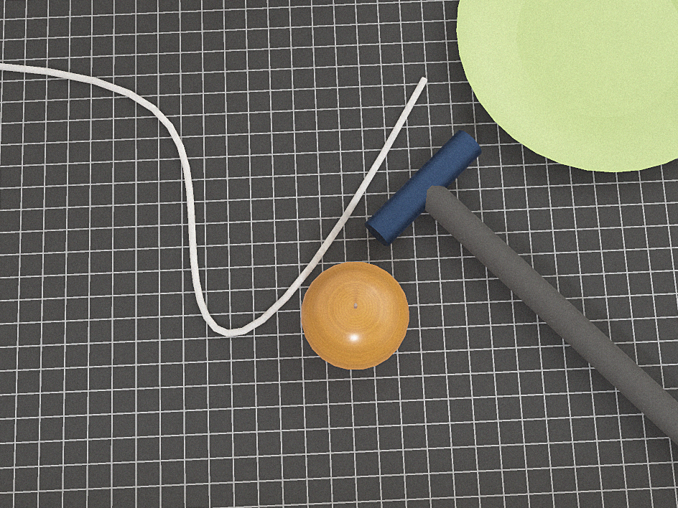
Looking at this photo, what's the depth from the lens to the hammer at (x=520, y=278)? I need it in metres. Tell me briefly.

I'd say 0.784 meters.

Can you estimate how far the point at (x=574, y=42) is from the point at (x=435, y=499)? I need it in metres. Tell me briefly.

Around 0.398 meters.

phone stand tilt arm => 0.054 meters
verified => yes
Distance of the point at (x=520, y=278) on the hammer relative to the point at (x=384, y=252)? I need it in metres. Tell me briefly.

0.111 meters or so.

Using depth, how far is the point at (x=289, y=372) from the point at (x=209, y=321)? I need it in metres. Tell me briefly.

It's about 0.076 meters.

